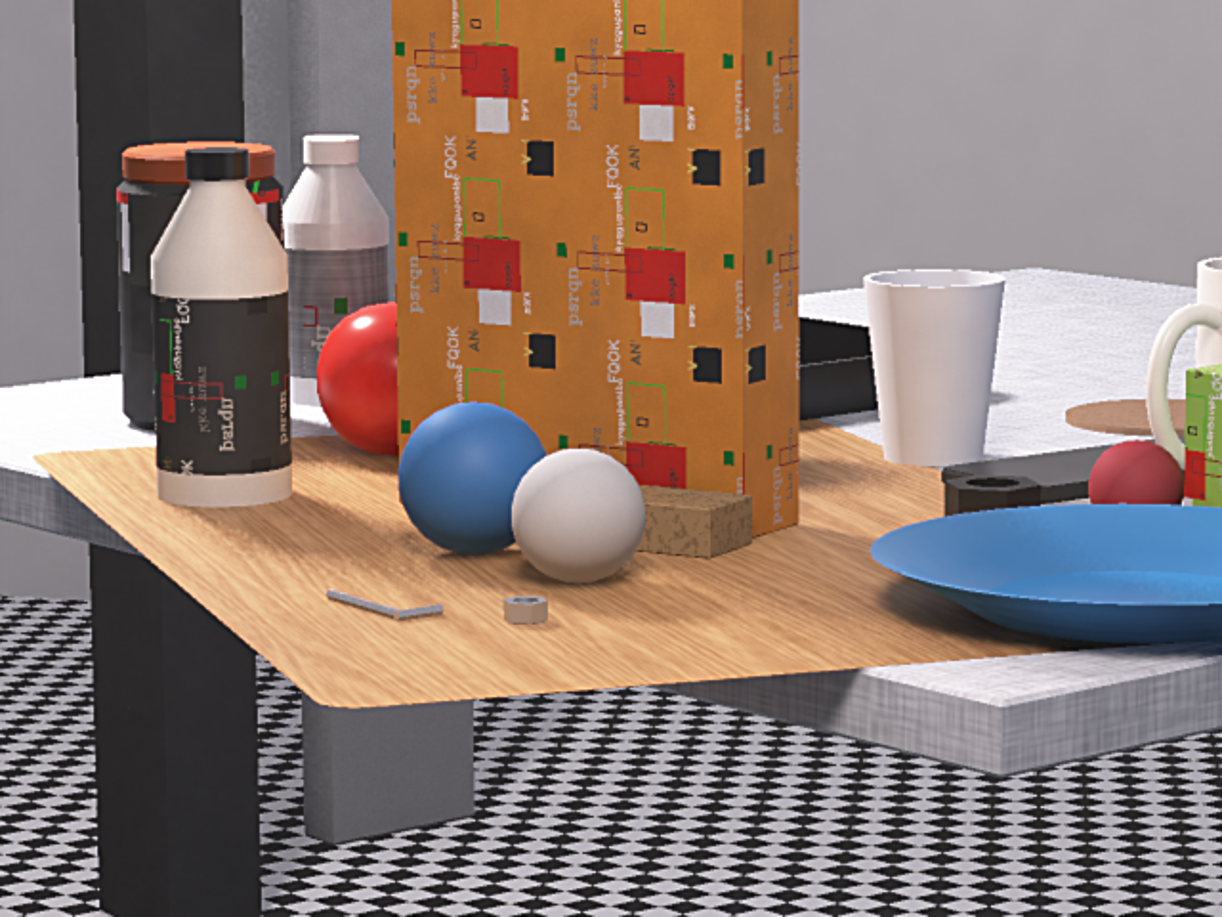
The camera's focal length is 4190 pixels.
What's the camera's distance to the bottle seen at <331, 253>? It's about 2.24 m away.
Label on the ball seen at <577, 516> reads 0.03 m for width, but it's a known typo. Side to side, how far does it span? Around 0.06 m, I'd say.
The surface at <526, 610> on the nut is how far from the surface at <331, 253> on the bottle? Around 0.59 m.
